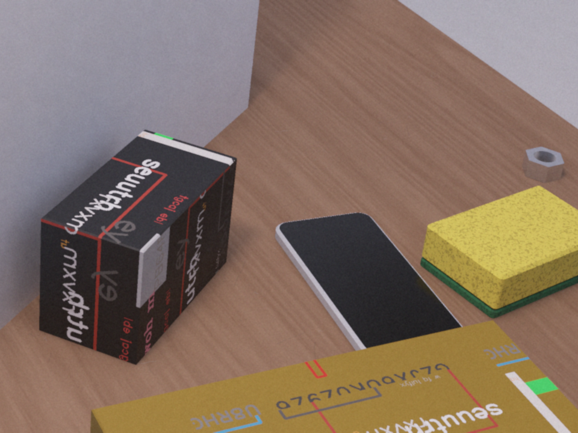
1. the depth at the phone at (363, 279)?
Roughly 82.4 cm.
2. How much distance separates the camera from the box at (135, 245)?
Roughly 70.8 cm.
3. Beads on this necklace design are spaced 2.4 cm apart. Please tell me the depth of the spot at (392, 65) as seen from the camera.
Roughly 110.3 cm.
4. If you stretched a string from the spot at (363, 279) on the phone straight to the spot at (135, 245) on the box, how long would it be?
Roughly 17.1 cm.
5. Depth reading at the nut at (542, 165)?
Roughly 96.1 cm.
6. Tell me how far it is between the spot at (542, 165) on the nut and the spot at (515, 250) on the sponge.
Roughly 15.1 cm.
